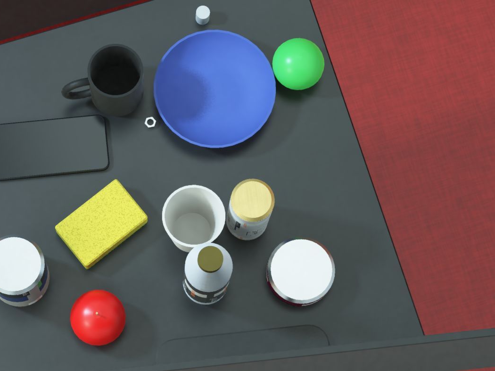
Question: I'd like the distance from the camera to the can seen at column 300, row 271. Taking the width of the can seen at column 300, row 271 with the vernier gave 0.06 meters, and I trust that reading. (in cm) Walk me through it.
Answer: Actual size = 6.0 cm (as stated)
Opposite edges: (270, 256), (330, 286)
Size in pixels = sqrt((330 - 270)^2 + (286 - 256)^2) = 67 px
Focal length ≈ 1670 px
Depth = focal length * actual size / size in pixels = 1670 * 6.0 / 67 = 149.6 cm
